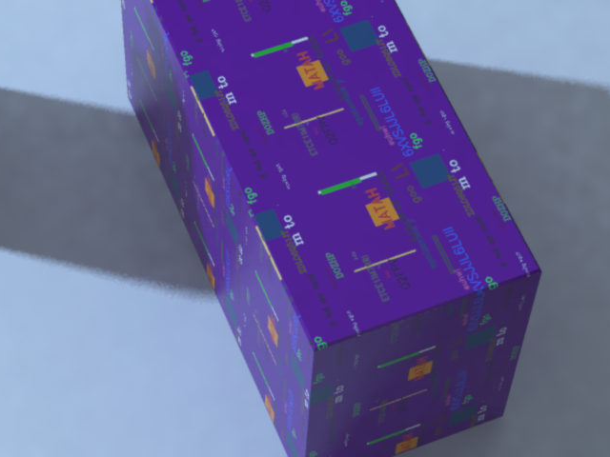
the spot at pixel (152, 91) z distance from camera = 0.664 metres
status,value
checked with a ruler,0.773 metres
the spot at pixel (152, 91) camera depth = 0.773 metres
